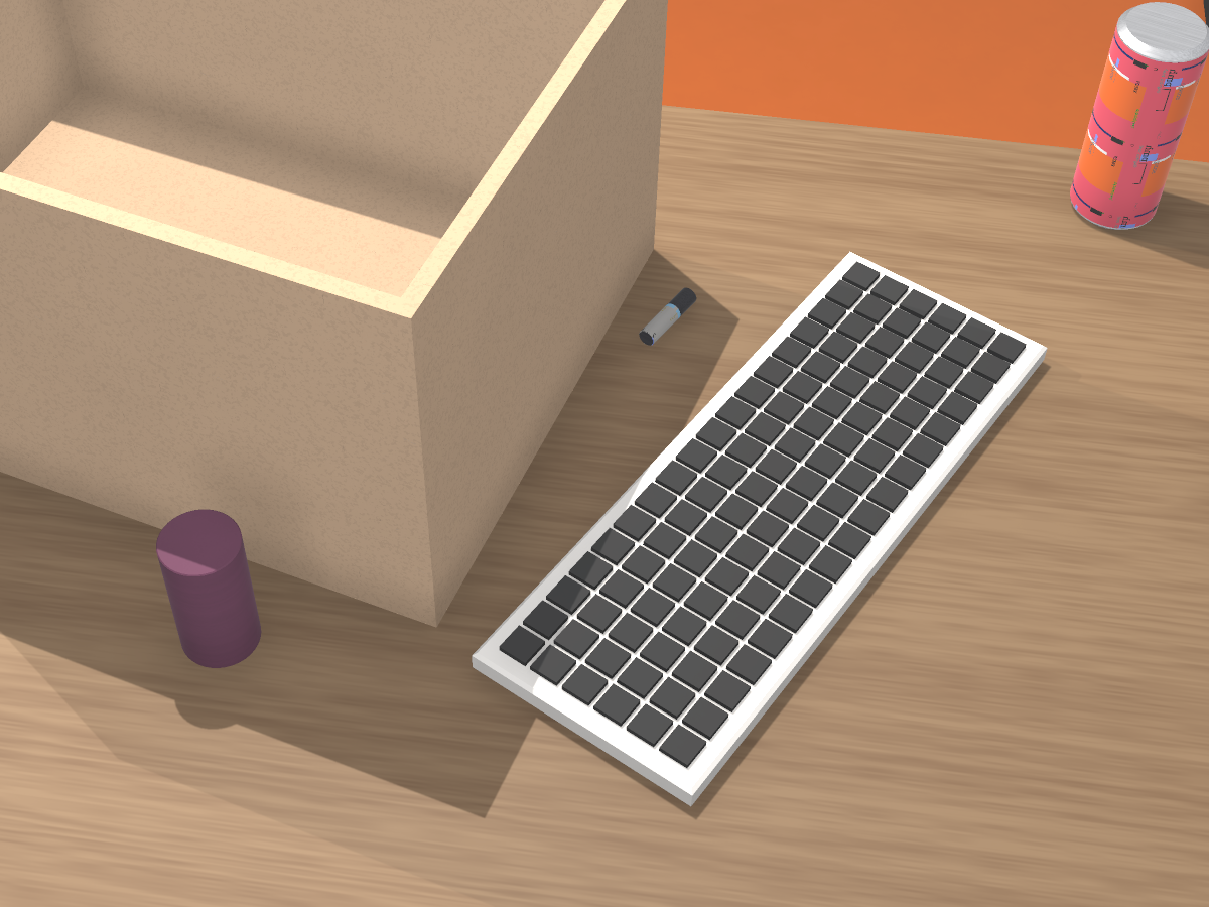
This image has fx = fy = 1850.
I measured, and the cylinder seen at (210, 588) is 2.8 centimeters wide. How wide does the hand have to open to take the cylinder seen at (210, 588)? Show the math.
Real size ≈ 2.8 cm (your figure)
There's nothing to calculate: the width is 2.8 cm.
